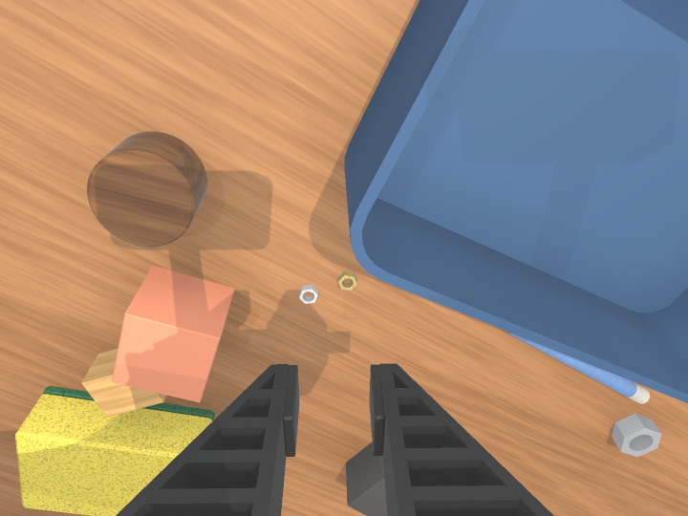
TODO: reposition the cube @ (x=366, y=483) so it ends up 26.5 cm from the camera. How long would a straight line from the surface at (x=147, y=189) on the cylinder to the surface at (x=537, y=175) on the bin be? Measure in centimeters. approximately 19.4 cm
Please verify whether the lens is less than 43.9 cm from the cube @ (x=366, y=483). yes
